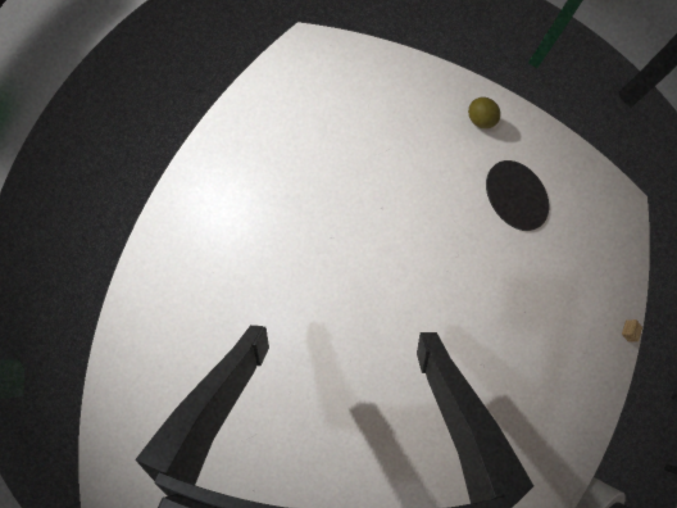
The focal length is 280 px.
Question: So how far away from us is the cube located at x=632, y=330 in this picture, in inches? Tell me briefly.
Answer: 8.3 in, roughly.

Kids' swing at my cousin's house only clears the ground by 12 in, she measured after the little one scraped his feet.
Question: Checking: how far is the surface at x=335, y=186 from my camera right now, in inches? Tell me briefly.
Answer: Maybe 11.4 in.

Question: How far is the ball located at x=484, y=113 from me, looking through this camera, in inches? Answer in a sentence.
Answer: I'd say 10.7 in.

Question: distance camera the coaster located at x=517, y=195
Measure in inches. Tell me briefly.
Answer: 10.9 in.

